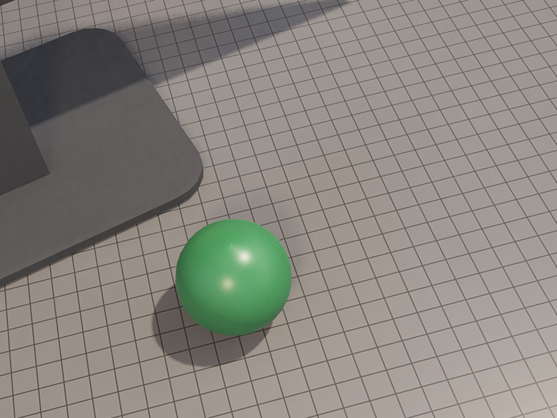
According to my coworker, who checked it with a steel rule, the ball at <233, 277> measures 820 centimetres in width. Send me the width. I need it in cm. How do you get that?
820 centimetres can't be right, so I'll go by the picture.
Distance from the camera: about 37.2 cm
Endpoints: (175, 277), (291, 277)
Size in pixels = 291 - 175 = 116 px
Focal length: about 790 px
Real size = distance from the camera * size in pixels / focal length = 37.2 * 116 / 790 = 5.5 cm
